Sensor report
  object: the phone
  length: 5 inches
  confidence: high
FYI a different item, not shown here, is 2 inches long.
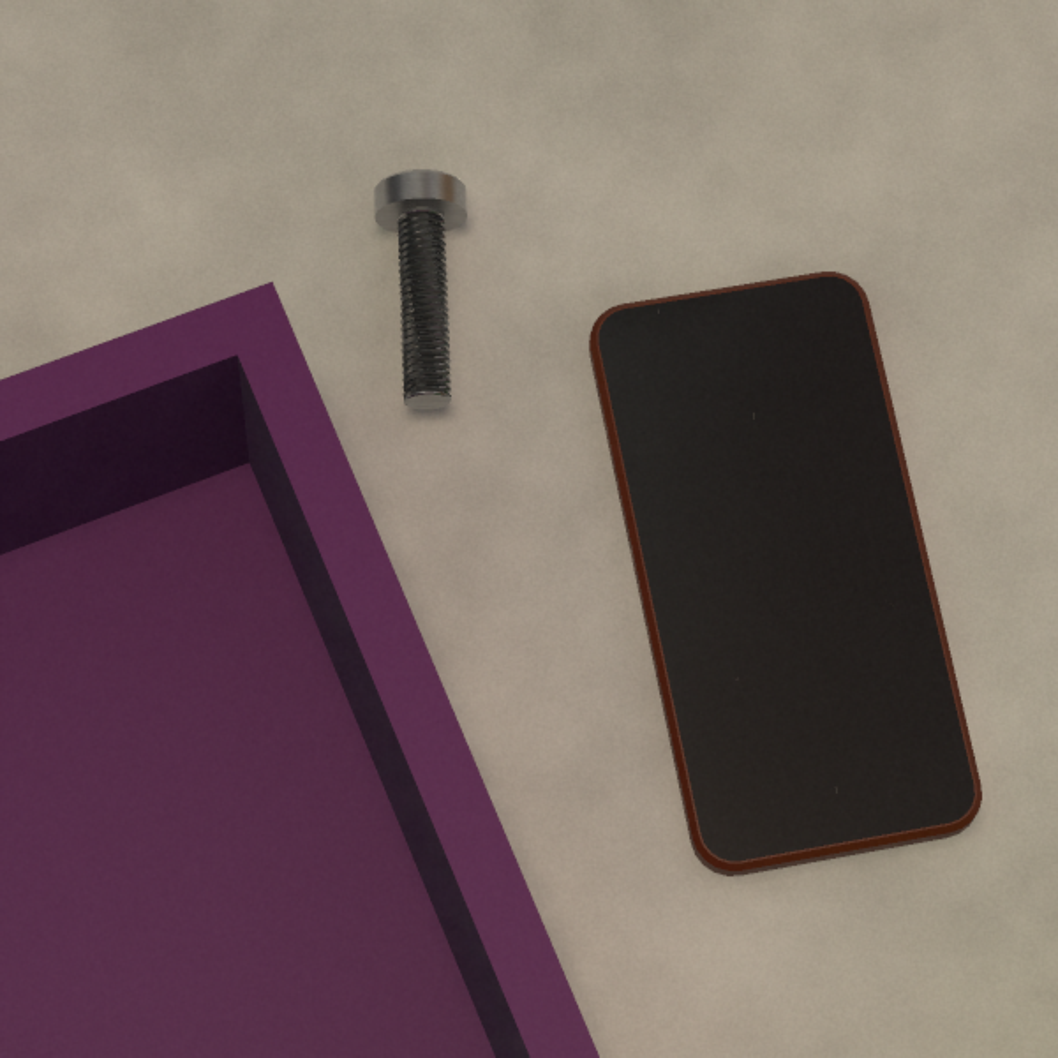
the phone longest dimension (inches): 5
